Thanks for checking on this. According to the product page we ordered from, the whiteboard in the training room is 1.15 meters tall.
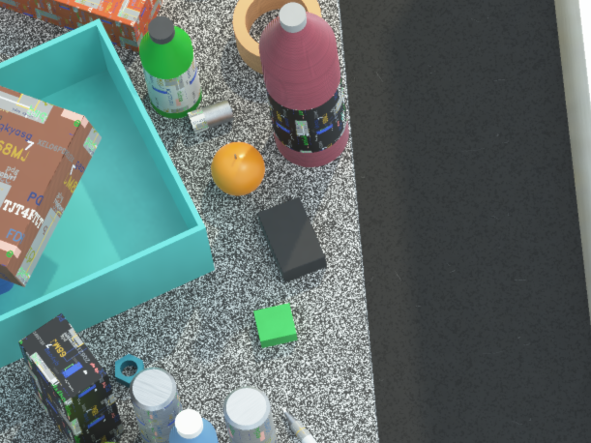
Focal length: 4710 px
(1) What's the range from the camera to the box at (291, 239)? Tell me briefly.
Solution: Around 5.46 meters.
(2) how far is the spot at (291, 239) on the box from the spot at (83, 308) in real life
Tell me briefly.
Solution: Close to 0.26 meters.
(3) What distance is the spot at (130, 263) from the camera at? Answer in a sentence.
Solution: The spot at (130, 263) sits about 5.37 meters away.
